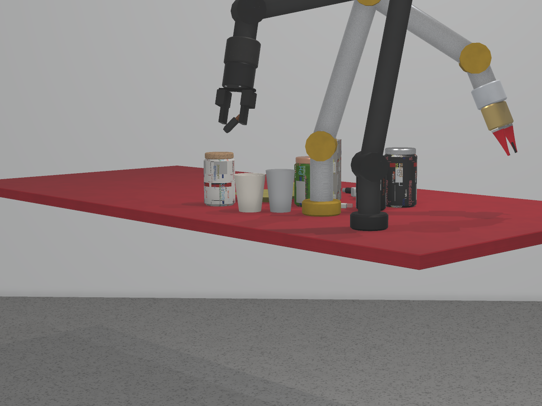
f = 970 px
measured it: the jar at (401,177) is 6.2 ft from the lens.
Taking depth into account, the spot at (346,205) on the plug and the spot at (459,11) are 6.6 ft apart.
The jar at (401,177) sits 6.2 ft from the camera.
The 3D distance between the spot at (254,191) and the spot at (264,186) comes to 1.5 ft.
